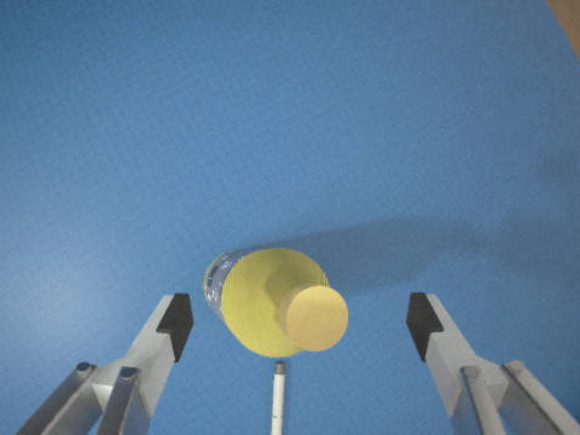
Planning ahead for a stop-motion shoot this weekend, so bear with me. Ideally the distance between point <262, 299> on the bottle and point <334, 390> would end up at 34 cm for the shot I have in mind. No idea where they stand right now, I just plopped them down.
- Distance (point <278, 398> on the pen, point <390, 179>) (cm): 25
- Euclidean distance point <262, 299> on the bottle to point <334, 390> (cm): 23
